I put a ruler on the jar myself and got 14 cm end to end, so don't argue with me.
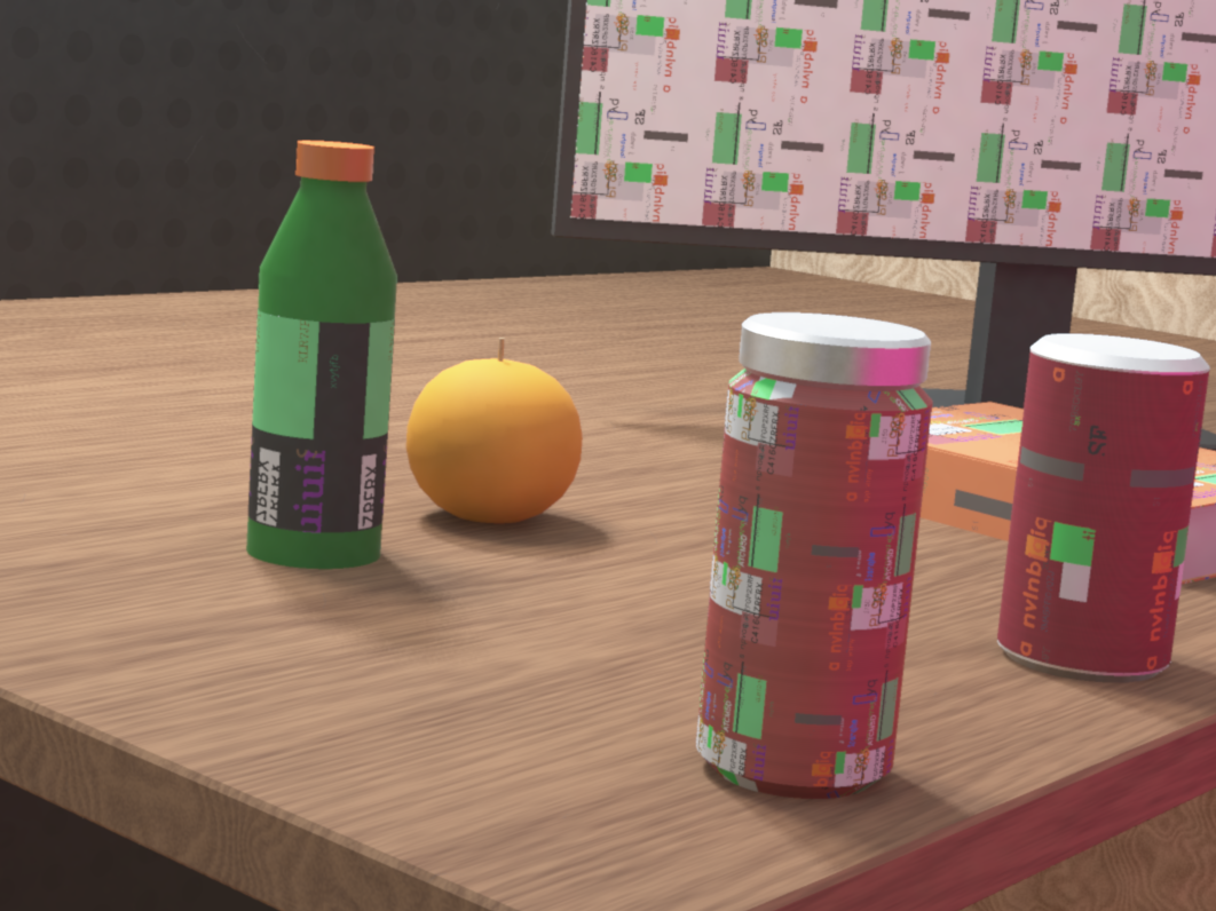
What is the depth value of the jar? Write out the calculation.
Physical span: about 14.0 cm (as stated)
Edge pixels: (788, 797), (838, 315)
Span in the image = sqrt((838 - 788)^2 + (797 - 315)^2) = 485 px
Focal length: about 2170 px
Depth = focal length * physical span / span in the image = 2170 * 14.0 / 485 = 62.6 cm
